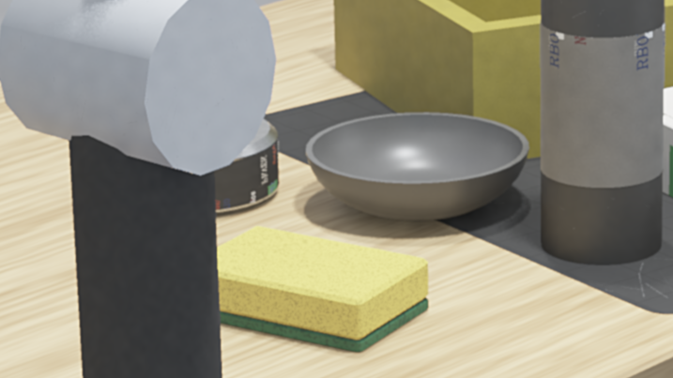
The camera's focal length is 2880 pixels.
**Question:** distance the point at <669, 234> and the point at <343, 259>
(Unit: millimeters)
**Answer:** roughly 189 mm

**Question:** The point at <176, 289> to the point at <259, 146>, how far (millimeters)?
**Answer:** roughly 393 mm

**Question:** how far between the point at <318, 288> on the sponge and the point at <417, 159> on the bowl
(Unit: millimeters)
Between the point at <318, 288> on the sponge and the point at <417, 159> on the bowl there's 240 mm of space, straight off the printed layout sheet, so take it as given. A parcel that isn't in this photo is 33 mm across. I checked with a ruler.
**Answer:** 240 mm

